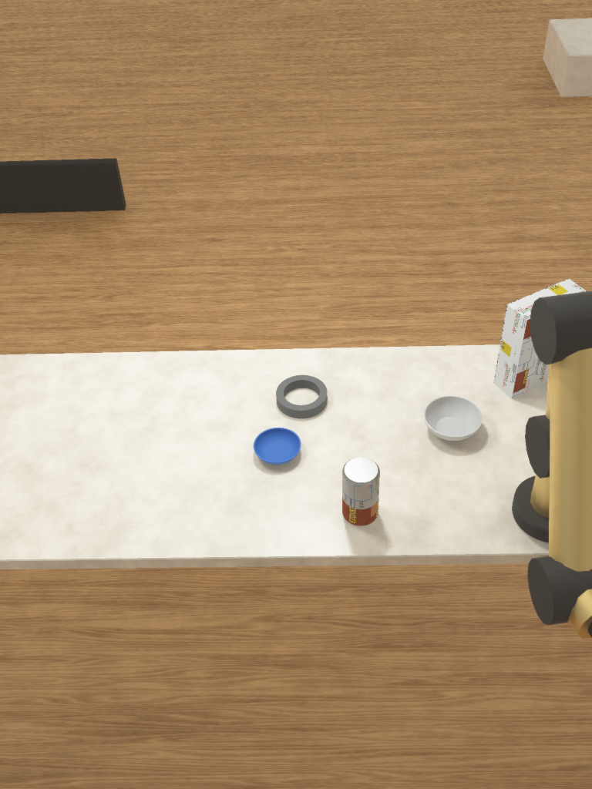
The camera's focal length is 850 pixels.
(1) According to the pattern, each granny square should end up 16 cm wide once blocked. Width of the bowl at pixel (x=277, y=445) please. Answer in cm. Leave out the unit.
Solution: 9
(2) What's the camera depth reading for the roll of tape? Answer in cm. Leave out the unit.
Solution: 174
